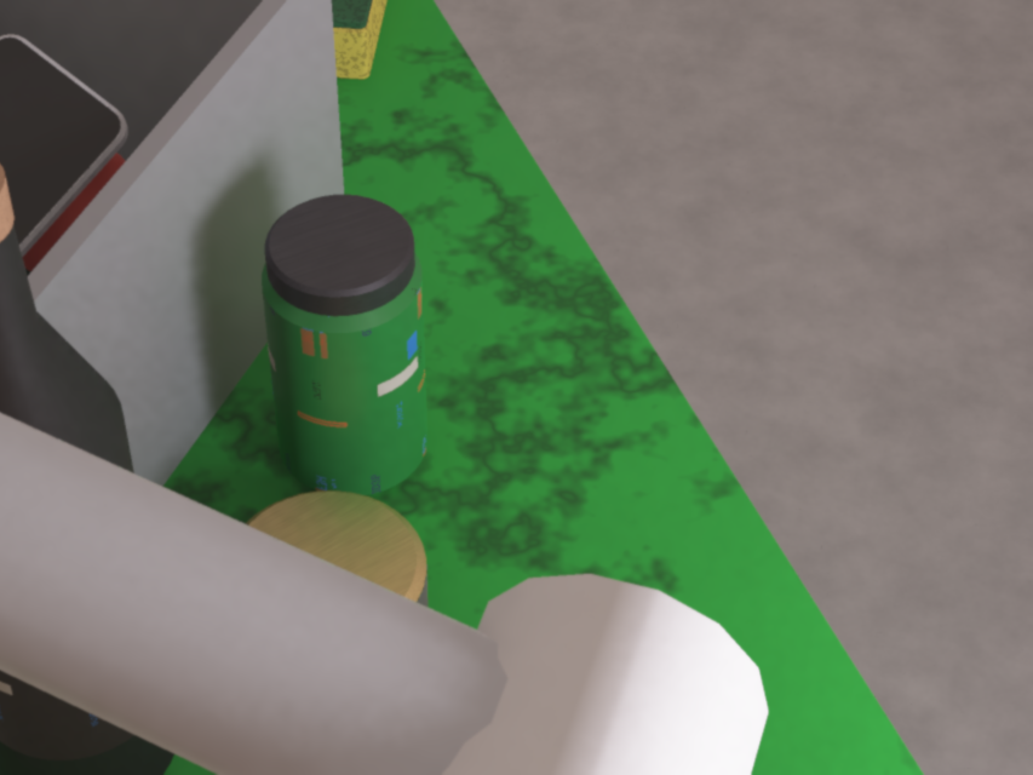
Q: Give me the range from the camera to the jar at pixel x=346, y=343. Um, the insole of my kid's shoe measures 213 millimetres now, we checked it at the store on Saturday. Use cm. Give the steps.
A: Physical size ≈ 13.5 cm
Opposite edges: (339, 194), (349, 492)
Size in pixels = √((349 - 339)² + (492 - 194)²) = 298 px
Focal length ≈ 2240 px
Depth = focal length · physical size / size in pixels = 2240 · 13.5 / 298 = 101.5 cm
